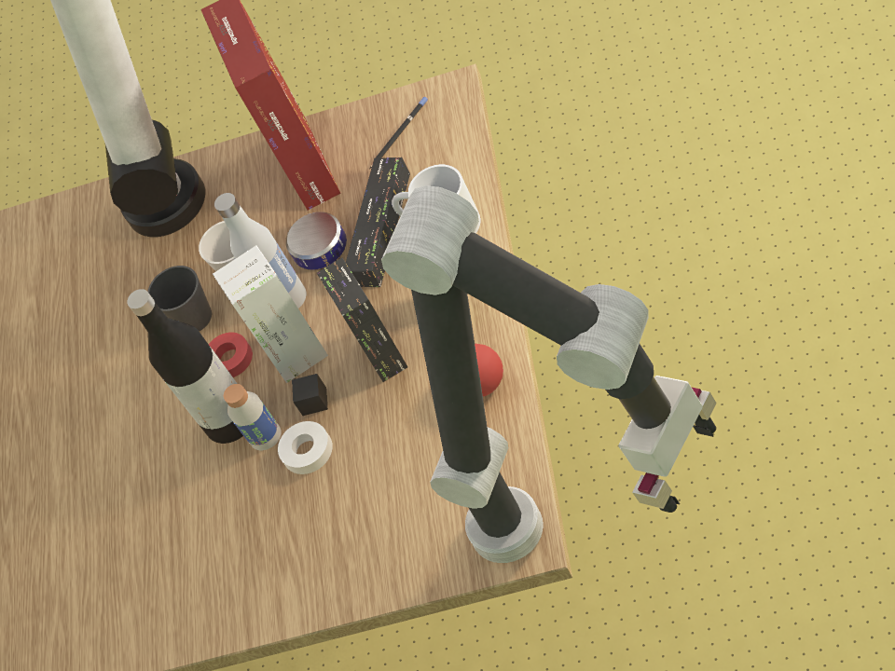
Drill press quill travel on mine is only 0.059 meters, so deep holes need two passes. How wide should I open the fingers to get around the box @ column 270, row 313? Just about 0.07 meters.
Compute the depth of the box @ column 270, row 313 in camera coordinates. The box @ column 270, row 313 sits about 2.49 meters away.
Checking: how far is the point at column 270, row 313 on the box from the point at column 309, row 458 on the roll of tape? Somewhere around 0.2 meters.
